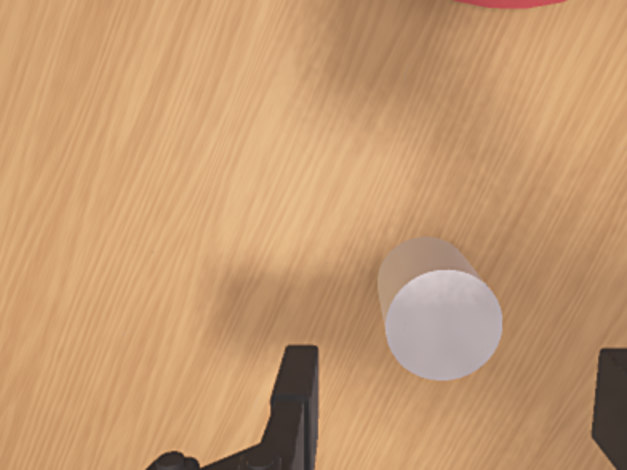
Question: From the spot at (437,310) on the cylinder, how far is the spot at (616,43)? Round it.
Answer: 0.13 metres

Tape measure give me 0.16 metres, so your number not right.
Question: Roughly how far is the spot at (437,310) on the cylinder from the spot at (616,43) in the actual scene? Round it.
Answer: 0.16 metres

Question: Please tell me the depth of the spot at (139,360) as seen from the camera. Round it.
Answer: 0.31 metres

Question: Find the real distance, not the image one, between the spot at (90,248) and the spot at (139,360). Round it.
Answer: 0.07 metres

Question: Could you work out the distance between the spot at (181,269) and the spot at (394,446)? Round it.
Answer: 0.15 metres

